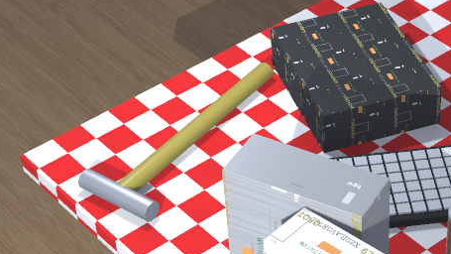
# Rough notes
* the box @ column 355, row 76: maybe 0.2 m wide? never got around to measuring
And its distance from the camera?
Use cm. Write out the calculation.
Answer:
Actual size ≈ 18.4 cm
Edges: (288, 92), (421, 58)
Size in pixels = sqrt((421 - 288)^2 + (92 - 58)^2) = 137 px
Focal length ≈ 1330 px
Depth = focal length * actual size / size in pixels = 1330 * 18.4 / 137 = 178.6 cm
